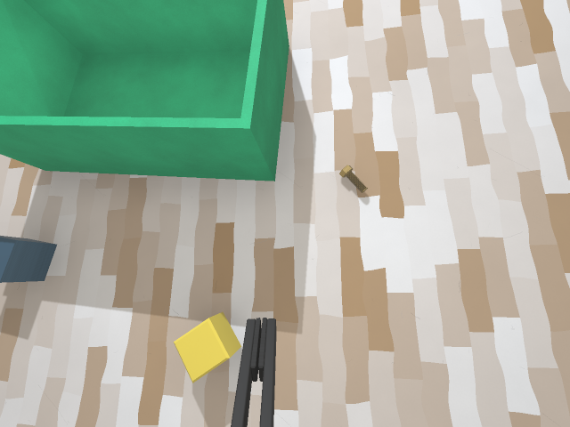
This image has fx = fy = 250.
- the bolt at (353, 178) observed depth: 19.3cm
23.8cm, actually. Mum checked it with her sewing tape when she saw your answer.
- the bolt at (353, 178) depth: 23.8cm
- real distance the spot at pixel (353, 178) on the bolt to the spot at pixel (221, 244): 14.1cm
